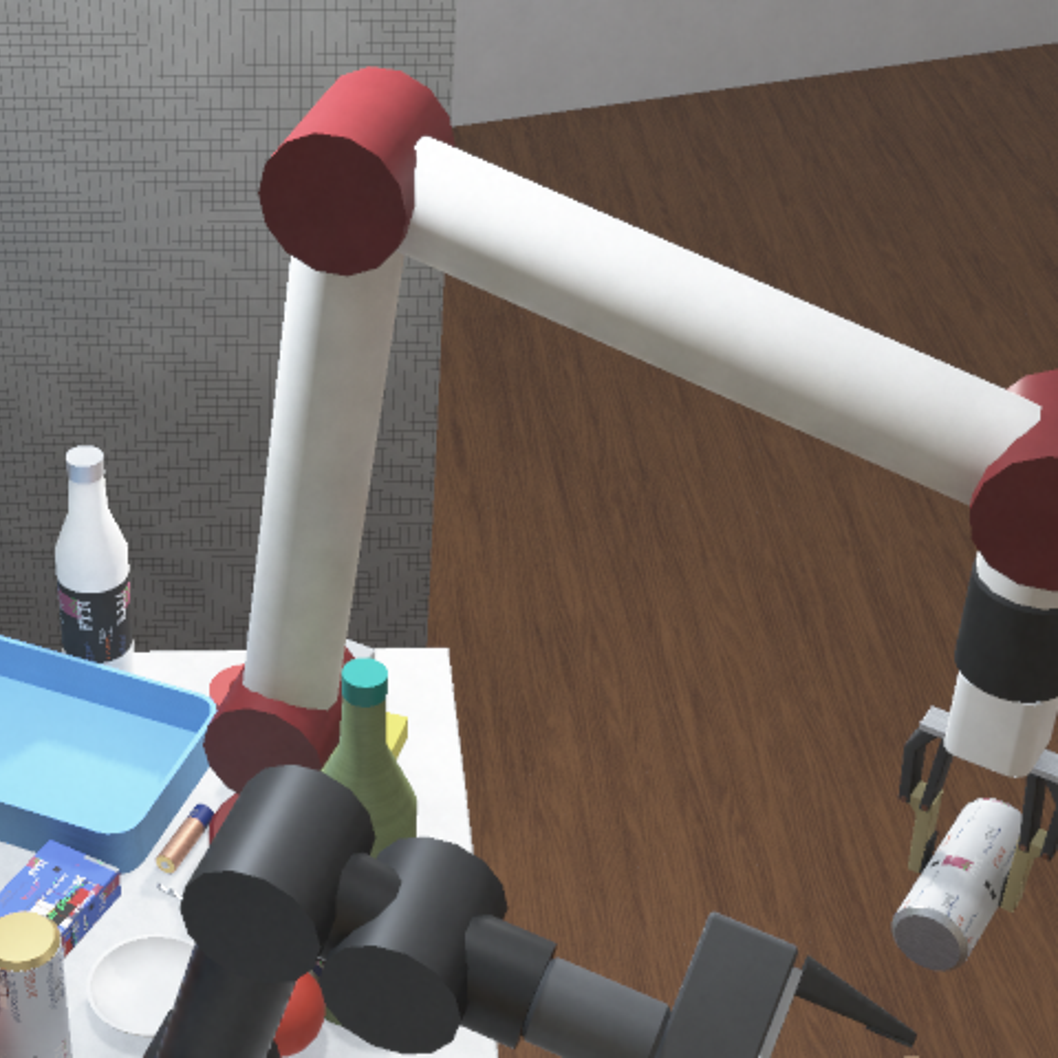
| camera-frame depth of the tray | 1.7 m |
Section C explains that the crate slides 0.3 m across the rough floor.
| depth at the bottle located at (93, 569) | 1.7 m |
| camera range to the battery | 1.6 m |
